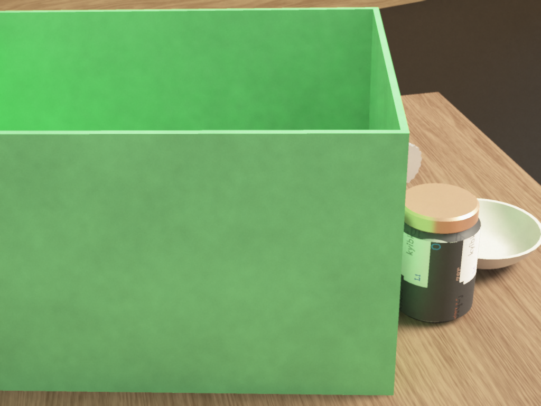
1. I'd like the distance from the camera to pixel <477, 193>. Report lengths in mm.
The camera is separated from pixel <477, 193> by 948 mm.
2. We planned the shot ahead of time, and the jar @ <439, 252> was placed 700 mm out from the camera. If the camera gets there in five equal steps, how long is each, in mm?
That would be 140 mm.
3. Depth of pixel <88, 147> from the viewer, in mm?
The distance between the lens and pixel <88, 147> is 571 mm.
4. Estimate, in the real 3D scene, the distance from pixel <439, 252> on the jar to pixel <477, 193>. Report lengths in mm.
The vector from pixel <439, 252> on the jar to pixel <477, 193> has a length of 273 mm.
